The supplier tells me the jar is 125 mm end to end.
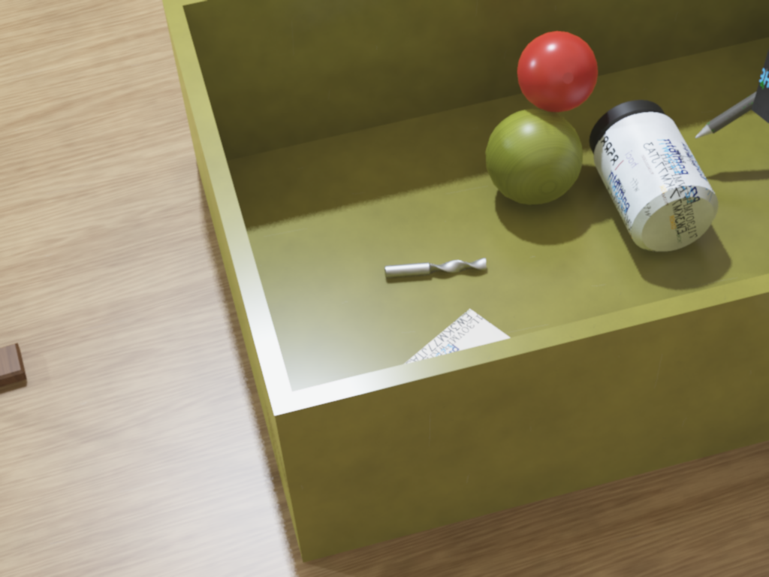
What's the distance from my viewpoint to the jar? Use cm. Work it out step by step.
Physical size = 12.5 cm, as given
Edges: (612, 109), (689, 244)
Size in pixels = sqrt((689 - 612)^2 + (244 - 109)^2) = 155 px
Focal length: about 1530 px
Distance from the camera = focal length * physical size / size in pixels = 1530 * 12.5 / 155 = 123.4 cm
